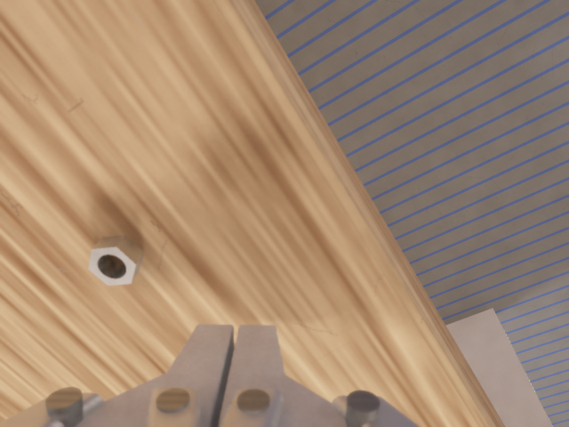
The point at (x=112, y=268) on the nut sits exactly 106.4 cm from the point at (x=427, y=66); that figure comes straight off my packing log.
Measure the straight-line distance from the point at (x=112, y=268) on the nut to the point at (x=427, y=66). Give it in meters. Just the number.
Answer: 1.064
